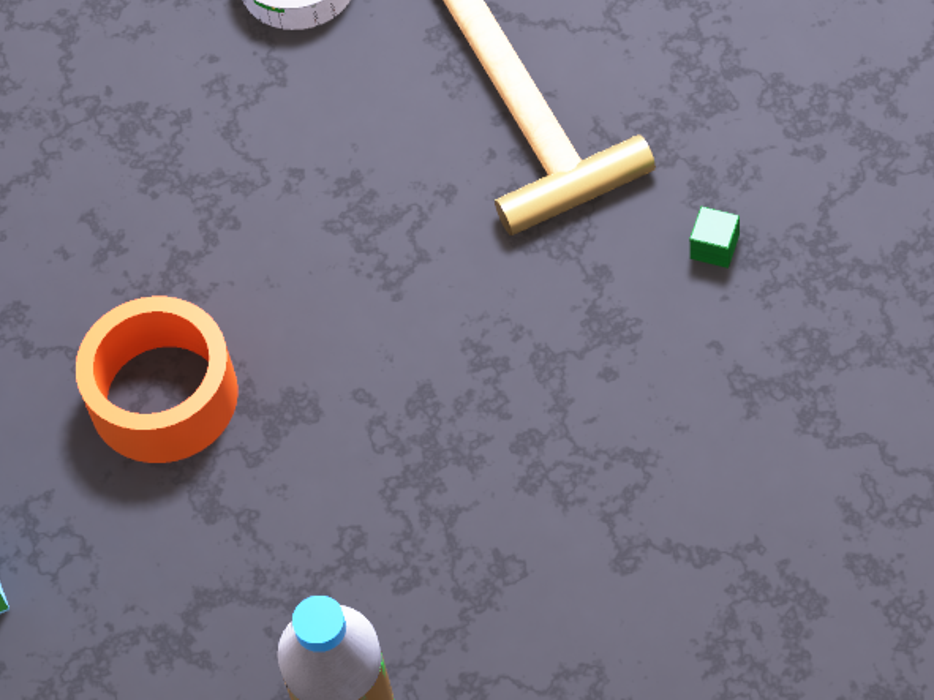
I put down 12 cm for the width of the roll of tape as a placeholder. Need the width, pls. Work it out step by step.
Depth ~ 184.4 cm
Endpoints: (85, 403), (228, 356)
Apparent size = sqrt((228 - 85)**2 + (403 - 356)**2) = 151 px
Focal length ~ 2840 px
True size = depth * apparent size / focal length = 184.4 * 151 / 2840 = 9.8 cm
